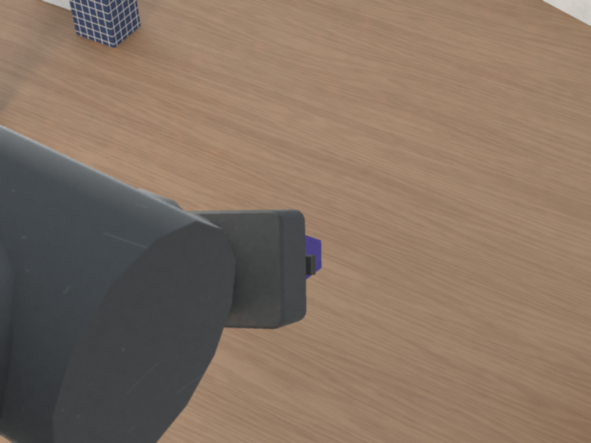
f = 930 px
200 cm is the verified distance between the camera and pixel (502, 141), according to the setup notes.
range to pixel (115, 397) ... 28.8 cm
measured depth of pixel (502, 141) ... 200 cm
